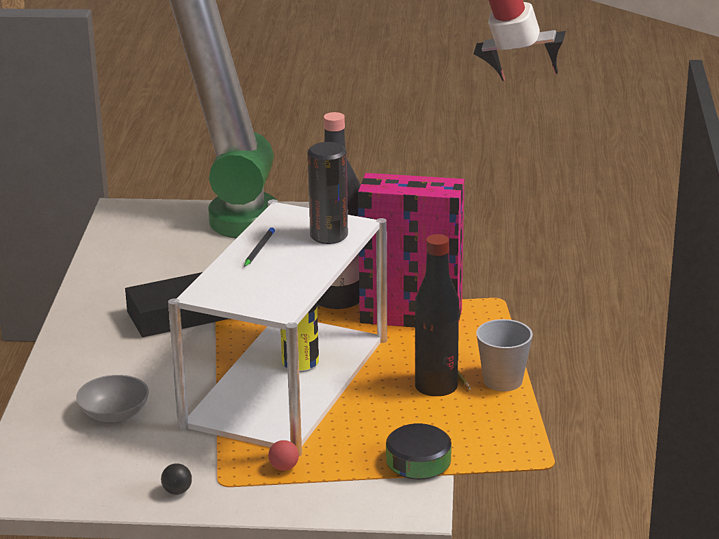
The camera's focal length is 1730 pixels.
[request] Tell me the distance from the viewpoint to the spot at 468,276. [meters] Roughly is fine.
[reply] 4.5 meters
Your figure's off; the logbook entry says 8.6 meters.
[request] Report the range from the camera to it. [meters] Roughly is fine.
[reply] 8.6 meters
